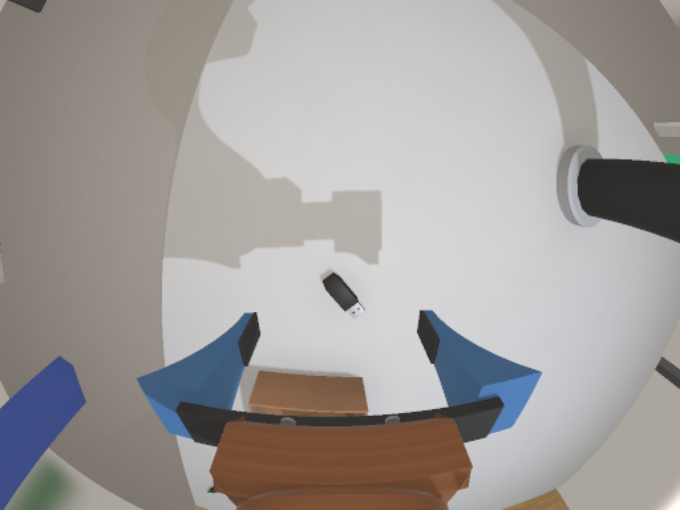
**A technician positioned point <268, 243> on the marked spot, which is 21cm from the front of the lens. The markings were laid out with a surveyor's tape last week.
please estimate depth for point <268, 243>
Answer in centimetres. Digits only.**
21

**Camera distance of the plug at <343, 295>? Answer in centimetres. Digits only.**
21

